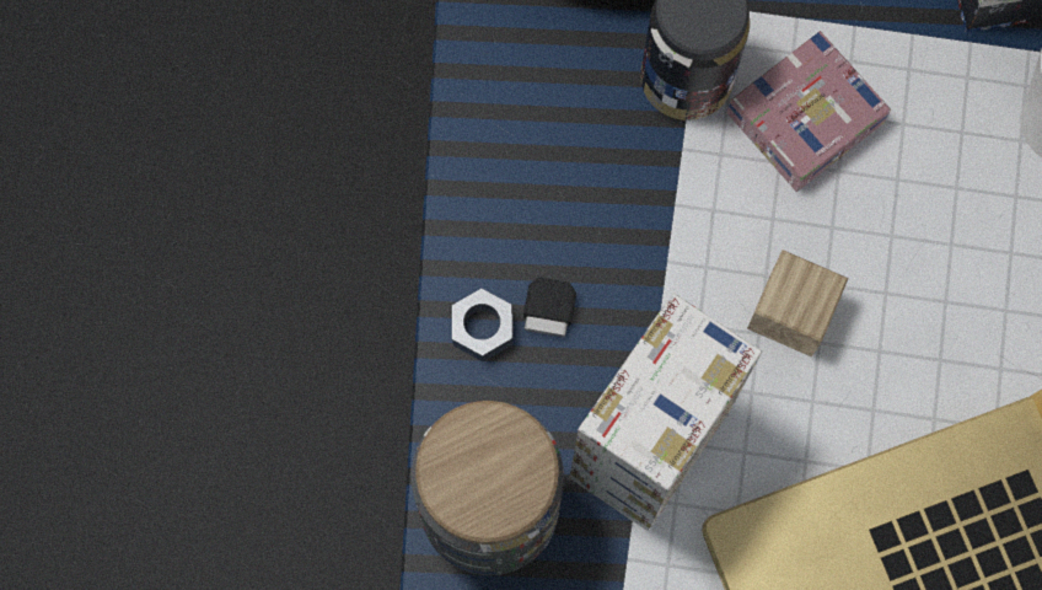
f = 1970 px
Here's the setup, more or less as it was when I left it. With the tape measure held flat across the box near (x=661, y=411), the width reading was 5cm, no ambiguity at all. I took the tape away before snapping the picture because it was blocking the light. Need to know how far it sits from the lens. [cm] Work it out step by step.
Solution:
Physical size = 5.0 cm (from the question)
Opposite edges: (613, 379), (707, 442)
Size in pixels = √((707 − 613)² + (442 − 379)²) = 113 px
Distance from the camera = focal length × physical size ÷ size in pixels = 1970 × 5.0 ÷ 113 = 87.2 cm
